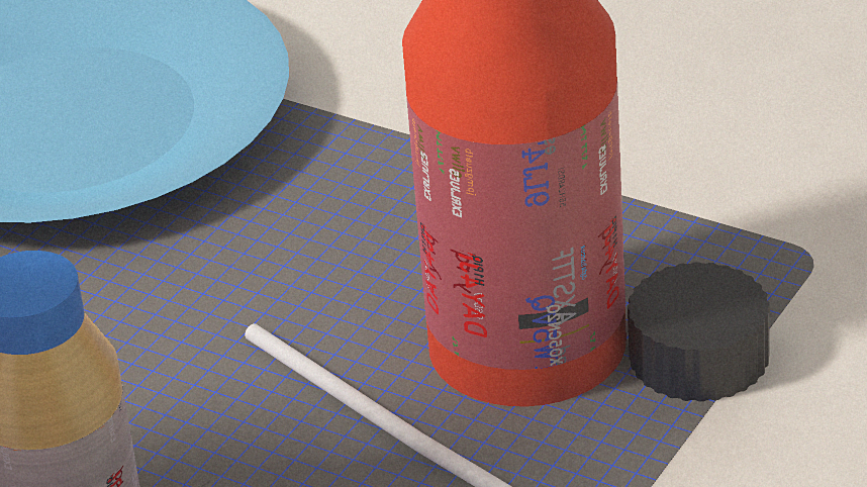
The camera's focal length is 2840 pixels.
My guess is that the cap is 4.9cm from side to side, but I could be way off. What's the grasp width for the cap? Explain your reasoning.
Depth ≈ 88.0 cm
Opposite edges: (629, 331), (769, 331)
Size in the image = 769 − 629 = 140 px
Physical size = depth × size in the image ÷ focal length = 88.0 × 140 ÷ 2840 = 4.3 cm
